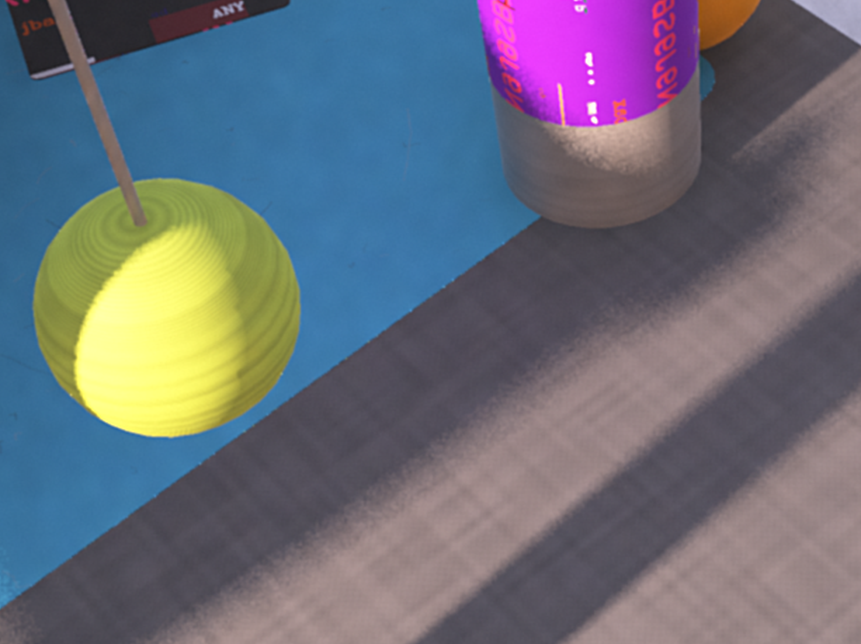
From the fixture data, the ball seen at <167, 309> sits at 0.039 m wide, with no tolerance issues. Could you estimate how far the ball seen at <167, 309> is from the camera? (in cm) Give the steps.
True size = 3.9 cm, as given
Edges: (74, 214), (261, 401)
Size in the image = √((261 - 74)² + (401 - 214)²) = 264 px
Focal length ≈ 1790 px
Distance from the camera = focal length · true size / size in the image = 1790 · 3.9 / 264 = 26.4 cm
